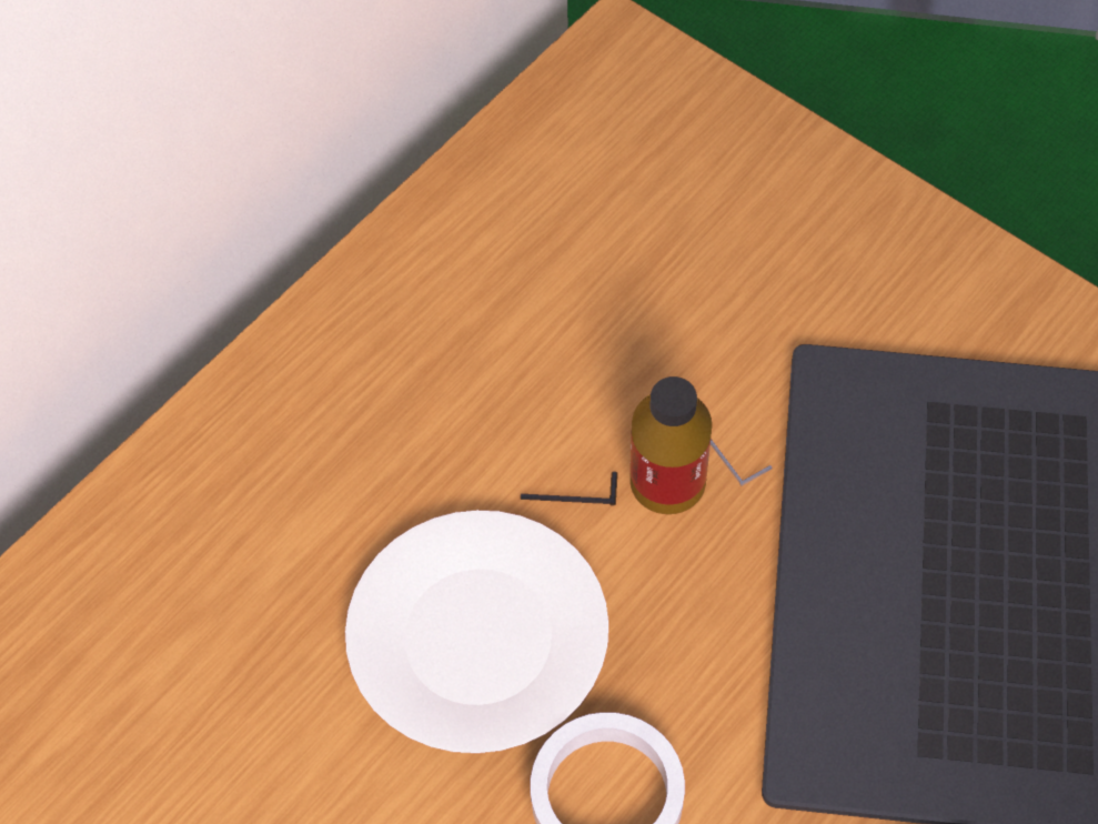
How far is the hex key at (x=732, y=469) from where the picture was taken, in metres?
Approx. 1.32 m.
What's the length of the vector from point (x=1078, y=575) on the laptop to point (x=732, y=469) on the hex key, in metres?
Approx. 0.24 m.
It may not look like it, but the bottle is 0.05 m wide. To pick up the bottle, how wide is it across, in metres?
0.05 m.
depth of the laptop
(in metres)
Approx. 1.23 m.
